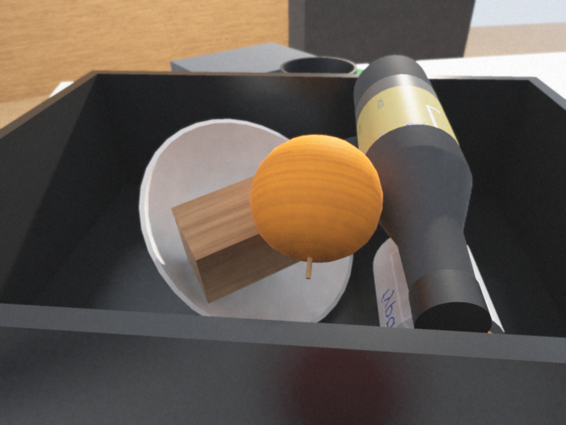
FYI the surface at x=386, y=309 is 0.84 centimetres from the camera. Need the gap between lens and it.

That 0.84 centimetres doesn't fit this picture. I'd estimate 25 centimetres.

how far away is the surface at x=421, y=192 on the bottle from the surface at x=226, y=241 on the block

10.7 centimetres.

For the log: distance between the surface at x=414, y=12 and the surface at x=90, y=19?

241.1 centimetres.

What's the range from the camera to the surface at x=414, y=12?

154 centimetres.

